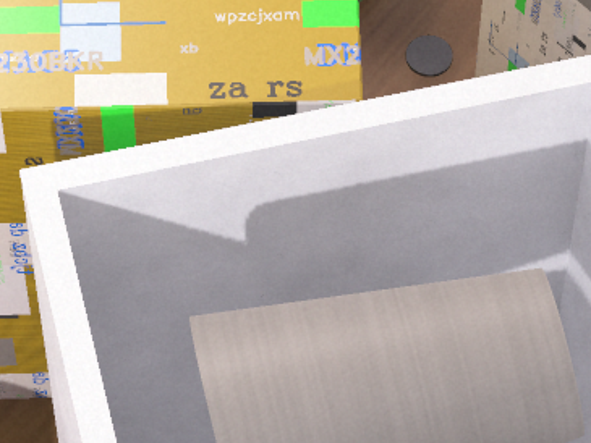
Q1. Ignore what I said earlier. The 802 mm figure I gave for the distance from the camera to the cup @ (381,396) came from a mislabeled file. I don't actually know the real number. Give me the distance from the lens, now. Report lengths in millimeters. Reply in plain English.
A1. That's 964 mm.

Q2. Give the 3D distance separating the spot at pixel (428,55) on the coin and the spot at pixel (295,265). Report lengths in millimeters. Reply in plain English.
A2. About 225 mm apart.

